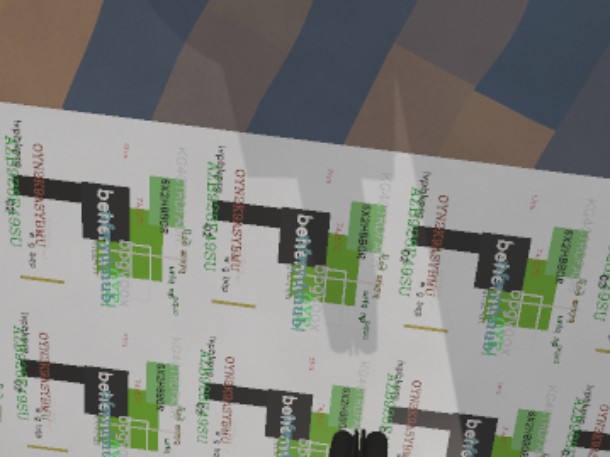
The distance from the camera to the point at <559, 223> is 15.8 cm.
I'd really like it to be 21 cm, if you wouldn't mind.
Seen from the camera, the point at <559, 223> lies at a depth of 15.8 cm.
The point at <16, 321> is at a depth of 19.1 cm.
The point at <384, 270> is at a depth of 16.9 cm.
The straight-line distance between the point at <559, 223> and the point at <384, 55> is 6.2 cm.
